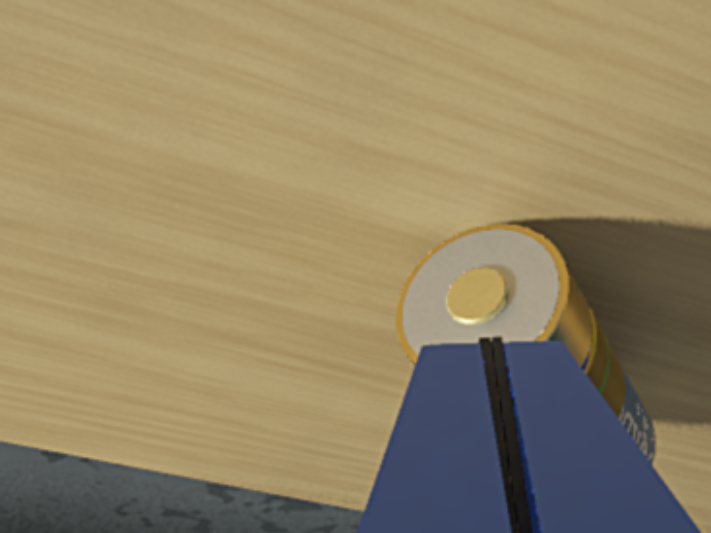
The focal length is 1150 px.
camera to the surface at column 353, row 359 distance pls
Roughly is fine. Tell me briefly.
Looks like 0.2 meters.
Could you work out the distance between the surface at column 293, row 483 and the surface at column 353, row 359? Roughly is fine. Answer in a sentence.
I get 0.05 meters.
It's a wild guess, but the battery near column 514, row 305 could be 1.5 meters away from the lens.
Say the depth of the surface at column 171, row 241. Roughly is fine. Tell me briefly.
0.17 meters or so.
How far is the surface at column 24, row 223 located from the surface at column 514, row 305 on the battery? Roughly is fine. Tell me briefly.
About 0.07 meters, straight-line.
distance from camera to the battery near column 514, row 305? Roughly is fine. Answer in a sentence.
I'd say 0.16 meters.
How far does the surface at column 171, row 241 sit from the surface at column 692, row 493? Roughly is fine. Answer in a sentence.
My estimate is 0.13 meters.
